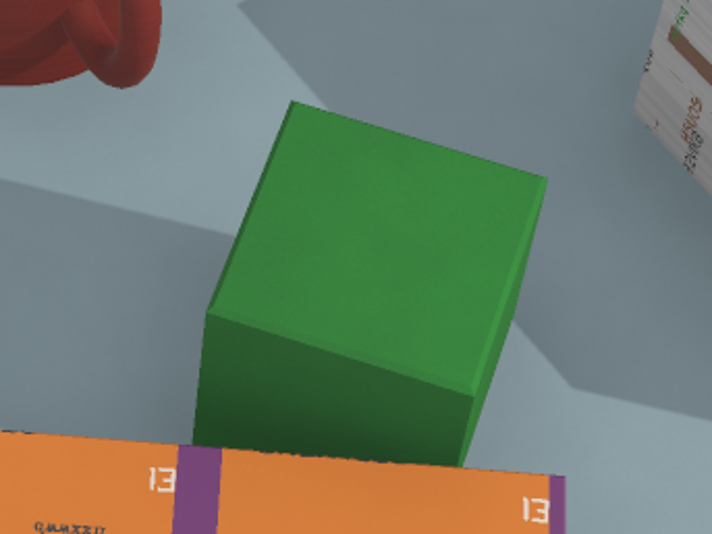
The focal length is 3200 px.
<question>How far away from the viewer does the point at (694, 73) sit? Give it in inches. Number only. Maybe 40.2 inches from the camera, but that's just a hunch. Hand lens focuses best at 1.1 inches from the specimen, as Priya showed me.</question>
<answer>31.4</answer>
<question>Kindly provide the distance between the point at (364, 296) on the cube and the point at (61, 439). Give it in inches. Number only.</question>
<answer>3</answer>
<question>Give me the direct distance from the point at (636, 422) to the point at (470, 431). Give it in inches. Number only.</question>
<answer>2.1</answer>
